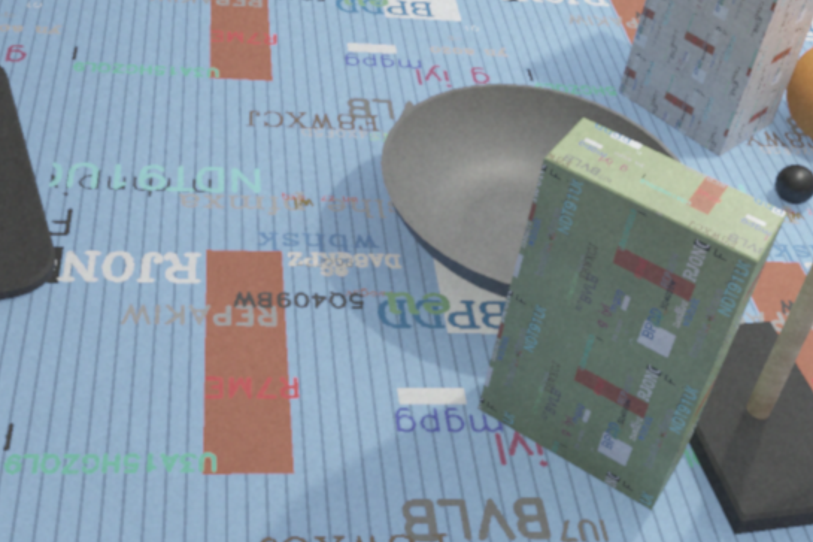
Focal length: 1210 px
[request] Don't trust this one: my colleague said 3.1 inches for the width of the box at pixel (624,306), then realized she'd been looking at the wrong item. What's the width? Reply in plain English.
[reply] That'd be about 4 inches.
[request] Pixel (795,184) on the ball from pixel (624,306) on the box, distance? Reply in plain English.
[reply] The distance is about 11.5 inches.
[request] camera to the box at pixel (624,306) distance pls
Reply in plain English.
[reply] Roughly 21.3 inches.
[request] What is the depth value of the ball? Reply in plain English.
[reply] Around 31 inches.
